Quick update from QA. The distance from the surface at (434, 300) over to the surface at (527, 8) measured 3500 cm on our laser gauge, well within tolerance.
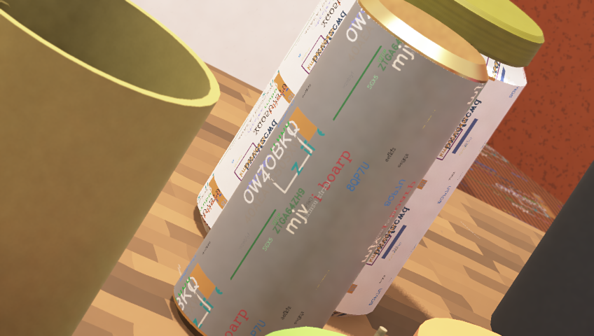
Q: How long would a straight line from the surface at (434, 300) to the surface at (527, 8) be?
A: That 3500 cm doesn't fit this picture. I'd estimate 3519 mm.
